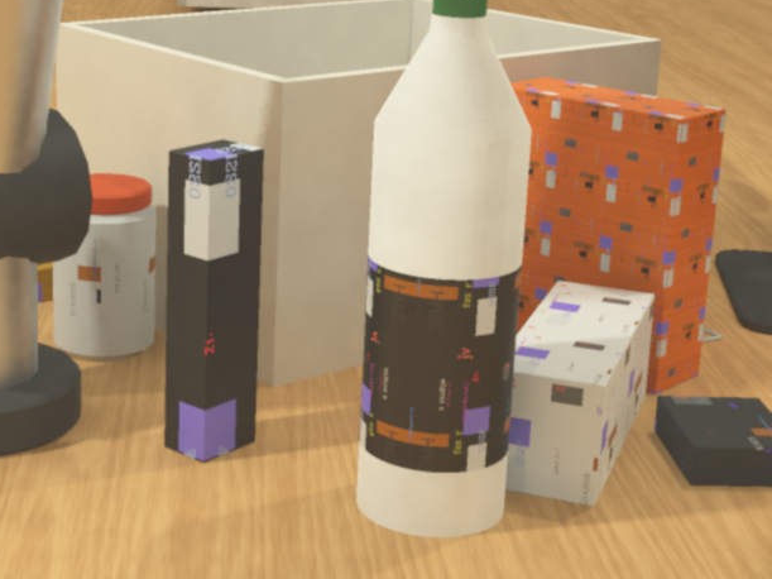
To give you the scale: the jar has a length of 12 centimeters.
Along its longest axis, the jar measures 12 centimeters.
